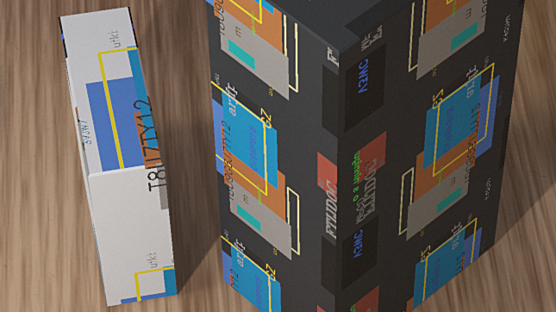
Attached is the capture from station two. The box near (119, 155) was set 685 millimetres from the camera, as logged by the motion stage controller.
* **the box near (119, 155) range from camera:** 685 millimetres
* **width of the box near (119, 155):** 29 millimetres
